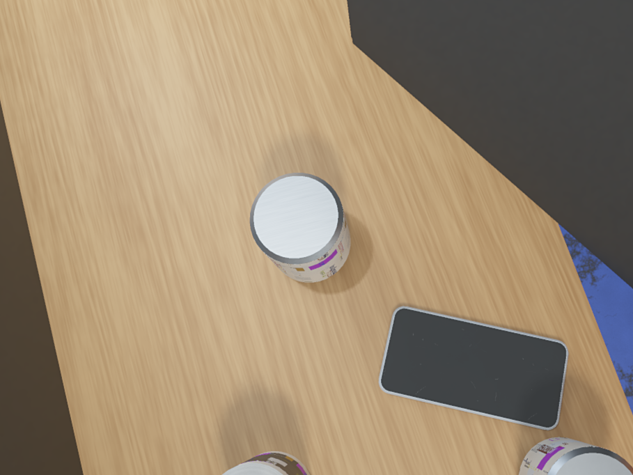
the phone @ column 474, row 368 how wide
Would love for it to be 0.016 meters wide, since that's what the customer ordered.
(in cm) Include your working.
Distance from the camera ≈ 63.1 cm
Opposite edges: (465, 411), (485, 324)
Size in pixels = sqrt((485 - 465)^2 + (411 - 324)^2) = 89 px
Focal length ≈ 720 px
Real size = distance from the camera * size in pixels / focal length = 63.1 * 89 / 720 = 7.8 cm
